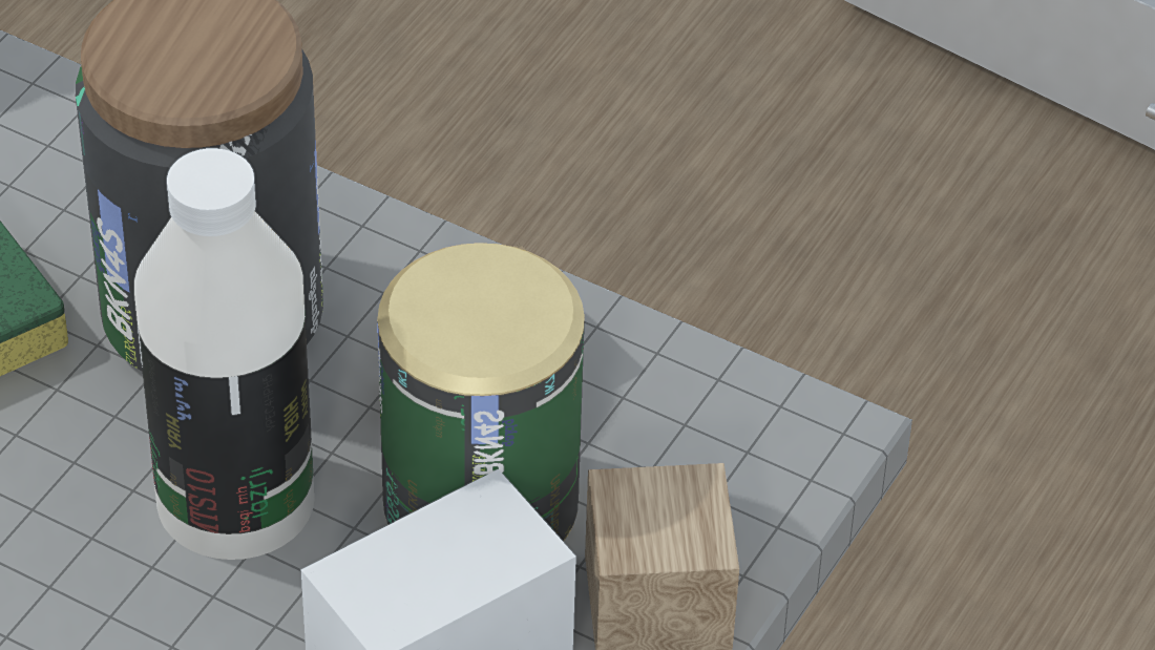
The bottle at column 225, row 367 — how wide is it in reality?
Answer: approximately 0.06 meters
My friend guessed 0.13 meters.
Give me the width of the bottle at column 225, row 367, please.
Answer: approximately 0.06 meters
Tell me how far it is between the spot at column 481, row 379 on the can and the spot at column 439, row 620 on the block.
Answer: approximately 0.09 meters
